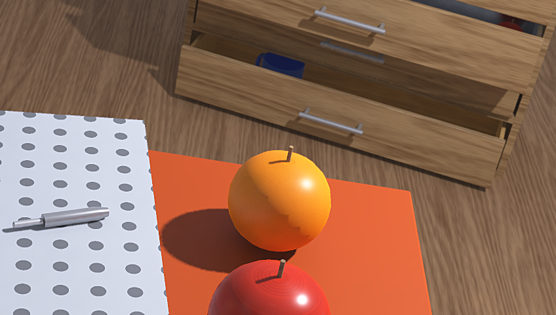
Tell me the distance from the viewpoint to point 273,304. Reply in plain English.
Somewhere near 533 mm.
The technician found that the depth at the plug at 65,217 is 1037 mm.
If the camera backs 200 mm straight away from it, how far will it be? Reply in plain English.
It works out to 1237 mm.
